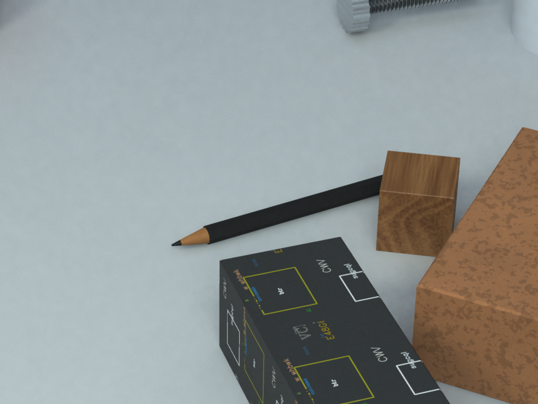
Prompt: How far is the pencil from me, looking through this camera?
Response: 74.2 centimeters.

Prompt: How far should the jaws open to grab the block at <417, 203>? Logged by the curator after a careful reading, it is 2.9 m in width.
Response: 2.9 m can't be right. It looks like about 2.9 centimeters.

